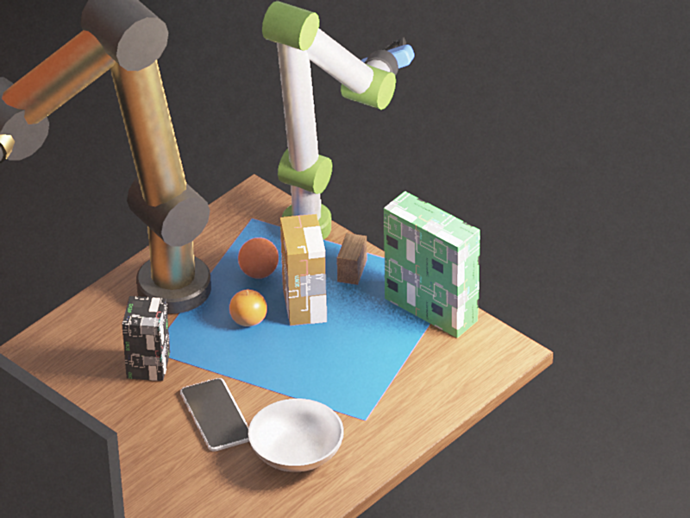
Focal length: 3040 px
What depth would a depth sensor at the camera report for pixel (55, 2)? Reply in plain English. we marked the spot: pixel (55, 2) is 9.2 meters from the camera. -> Depth: 9.2 meters.
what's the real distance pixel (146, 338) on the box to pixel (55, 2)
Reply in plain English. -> It comes to 2.73 meters.
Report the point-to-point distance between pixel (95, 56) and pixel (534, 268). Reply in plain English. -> Straight line: 2.14 meters.
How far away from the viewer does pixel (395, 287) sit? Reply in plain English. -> It's 6.9 meters away.
